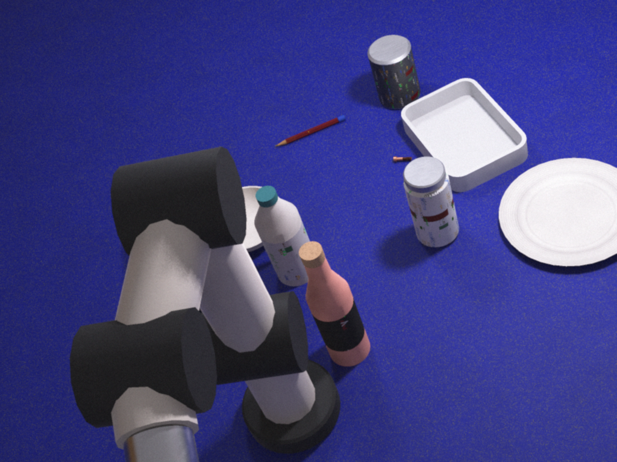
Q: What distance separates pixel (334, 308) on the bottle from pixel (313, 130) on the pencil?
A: 0.5 m
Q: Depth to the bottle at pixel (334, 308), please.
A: 1.24 m
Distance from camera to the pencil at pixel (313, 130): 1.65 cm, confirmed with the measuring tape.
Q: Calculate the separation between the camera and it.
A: About 1.65 m, going by the photo. Is 1.65 cm a typo?
